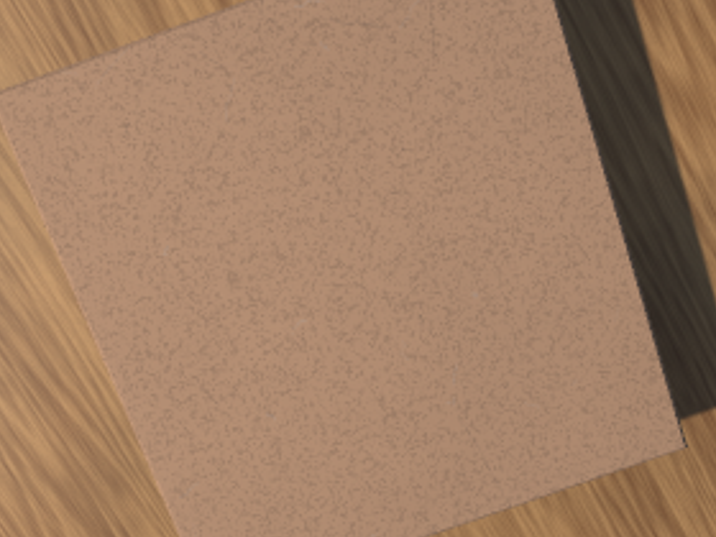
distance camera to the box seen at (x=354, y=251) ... 216 mm
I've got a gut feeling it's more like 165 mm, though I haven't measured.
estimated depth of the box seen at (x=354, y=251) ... 216 mm
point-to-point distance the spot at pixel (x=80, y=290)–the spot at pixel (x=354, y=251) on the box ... 58 mm
